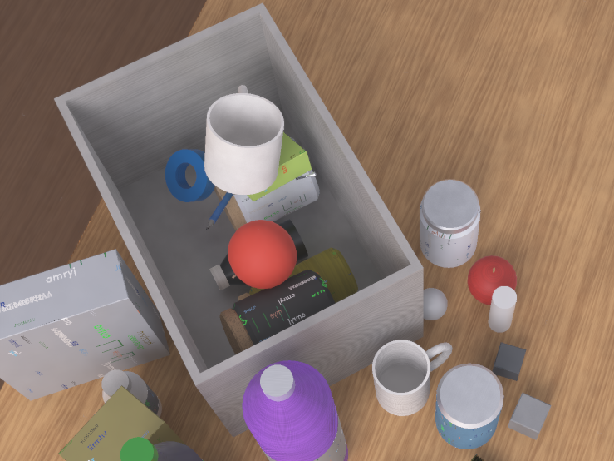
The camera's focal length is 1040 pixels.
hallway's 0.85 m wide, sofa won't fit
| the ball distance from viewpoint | 1.25 m. |
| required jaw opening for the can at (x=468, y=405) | 0.07 m. |
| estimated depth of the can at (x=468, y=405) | 1.13 m. |
